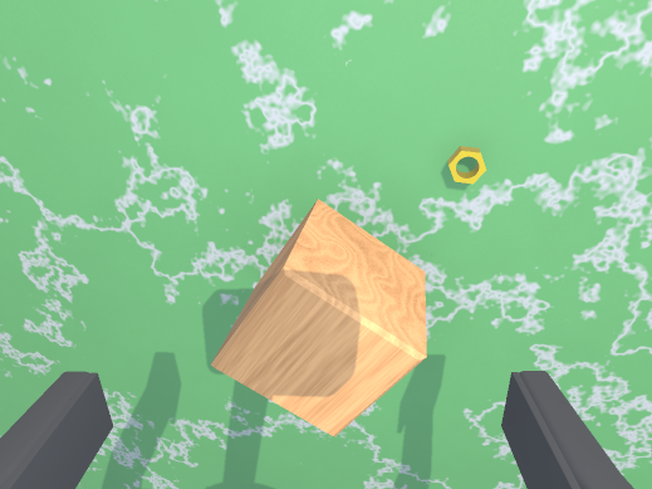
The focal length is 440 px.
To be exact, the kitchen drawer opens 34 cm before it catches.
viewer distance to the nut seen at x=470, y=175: 13.1 cm
